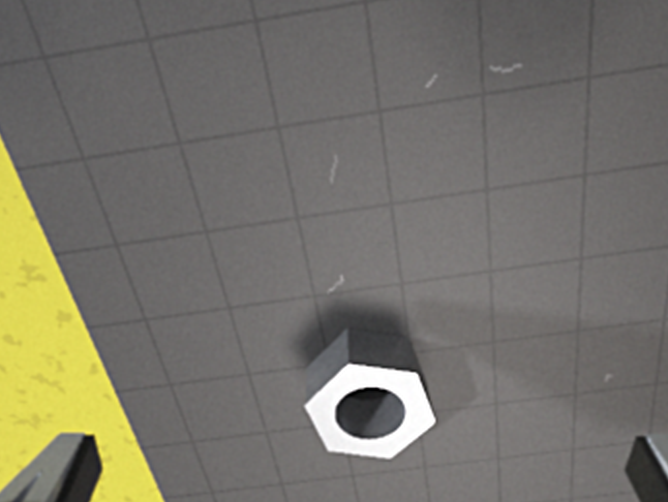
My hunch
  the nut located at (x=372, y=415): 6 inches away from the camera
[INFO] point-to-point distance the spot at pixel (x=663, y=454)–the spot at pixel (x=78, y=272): 6 inches
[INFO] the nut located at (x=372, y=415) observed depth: 8 inches
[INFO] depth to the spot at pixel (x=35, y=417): 8 inches
